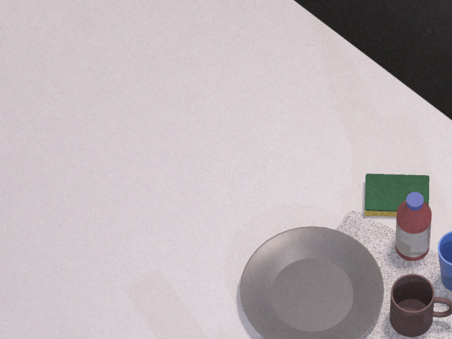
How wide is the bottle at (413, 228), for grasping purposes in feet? about 0.2 ft
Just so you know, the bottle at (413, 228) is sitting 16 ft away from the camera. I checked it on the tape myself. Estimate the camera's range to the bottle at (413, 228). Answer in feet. 16 ft
